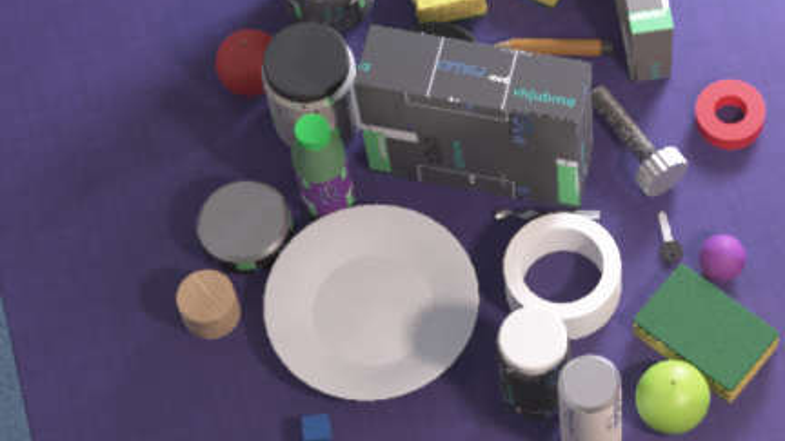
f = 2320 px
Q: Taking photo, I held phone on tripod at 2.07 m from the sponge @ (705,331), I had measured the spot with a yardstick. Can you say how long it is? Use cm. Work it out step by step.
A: Distance from the camera: about 207.0 cm (your figure)
Opposite edges: (654, 295), (757, 370)
Span in the image = sqrt((757 - 654)^2 + (370 - 295)^2) = 127 px
Physical span = distance from the camera * span in the image / focal length = 207.0 * 127 / 2320 = 11.3 cm
